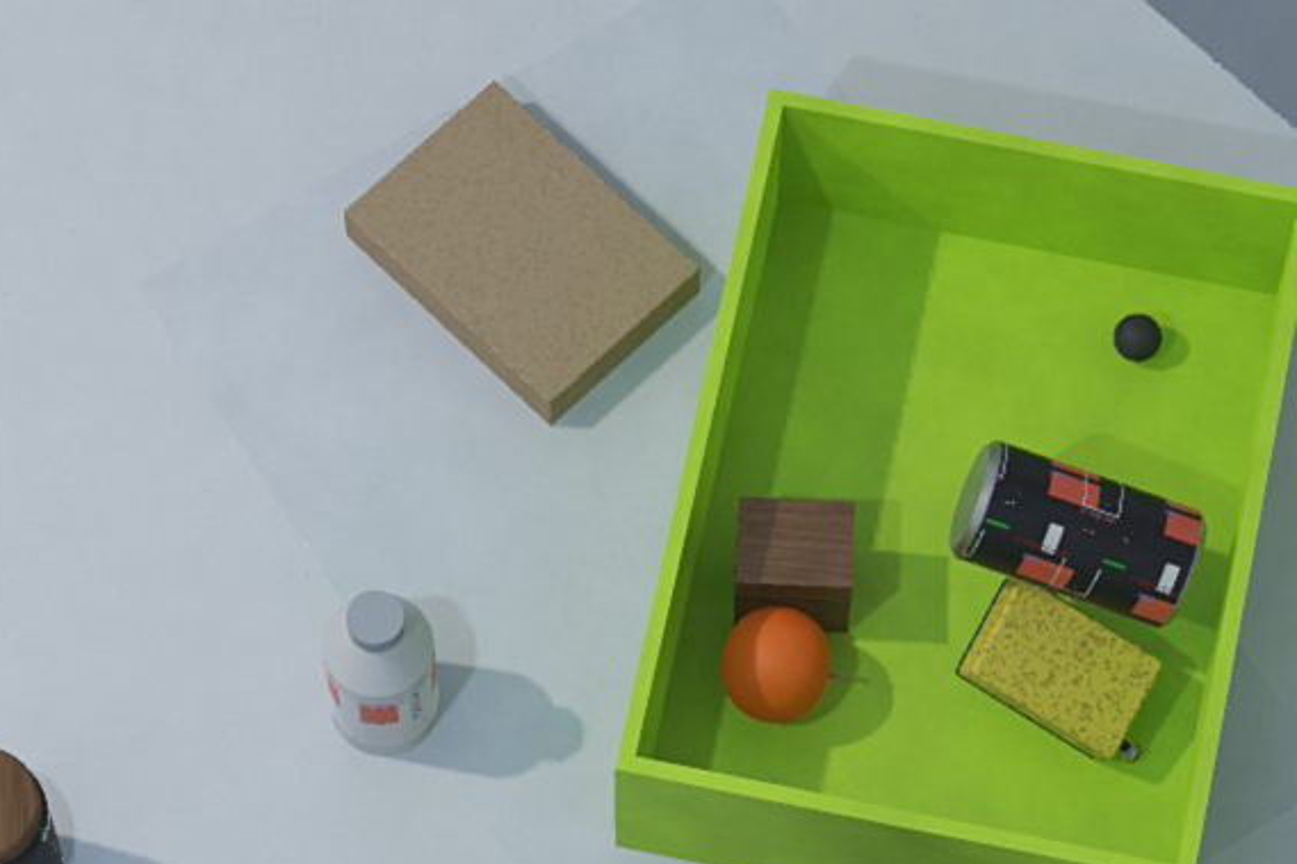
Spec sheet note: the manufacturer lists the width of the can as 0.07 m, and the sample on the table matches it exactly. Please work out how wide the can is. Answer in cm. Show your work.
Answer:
Real span ~ 7.0 cm, as given
So the width is 7.0 cm.
